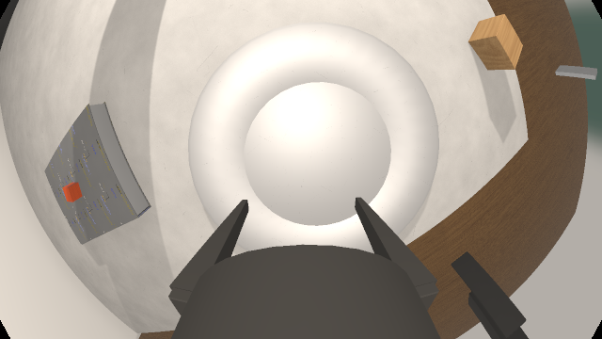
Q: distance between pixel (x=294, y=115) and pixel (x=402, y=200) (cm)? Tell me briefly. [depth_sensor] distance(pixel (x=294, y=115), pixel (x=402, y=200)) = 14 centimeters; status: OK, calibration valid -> According to the information above, 14 centimeters.
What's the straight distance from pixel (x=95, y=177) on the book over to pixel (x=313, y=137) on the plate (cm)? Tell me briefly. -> It comes to 26 centimeters.
